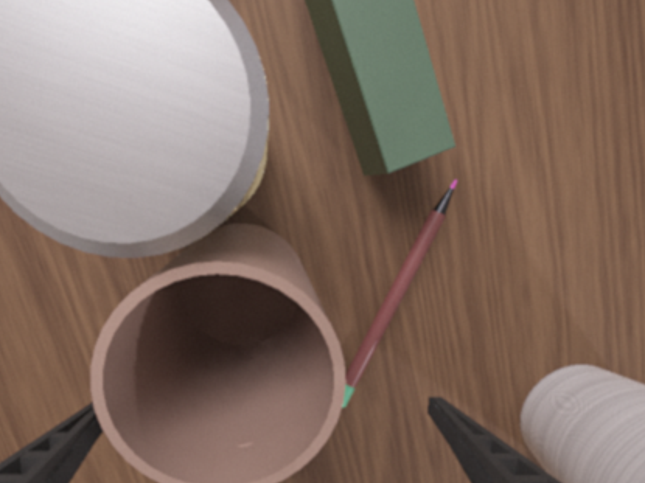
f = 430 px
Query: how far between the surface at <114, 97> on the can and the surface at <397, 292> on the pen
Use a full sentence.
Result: The vector from the surface at <114, 97> on the can to the surface at <397, 292> on the pen has a length of 16.7 cm.
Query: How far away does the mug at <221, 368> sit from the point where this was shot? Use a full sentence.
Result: The mug at <221, 368> sits 18.7 cm from the camera.
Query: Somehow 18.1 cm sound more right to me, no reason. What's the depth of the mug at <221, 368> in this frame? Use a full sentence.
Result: The camera is separated from the mug at <221, 368> by 18.7 cm.
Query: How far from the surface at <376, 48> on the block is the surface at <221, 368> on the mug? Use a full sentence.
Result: From the surface at <221, 368> on the mug to the surface at <376, 48> on the block it is 14.6 cm.
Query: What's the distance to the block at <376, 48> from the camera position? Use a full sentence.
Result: The block at <376, 48> has a depth from the camera of 17.2 cm.
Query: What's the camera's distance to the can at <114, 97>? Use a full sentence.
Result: Relative to the camera, the can at <114, 97> sits at a depth of 9 cm.
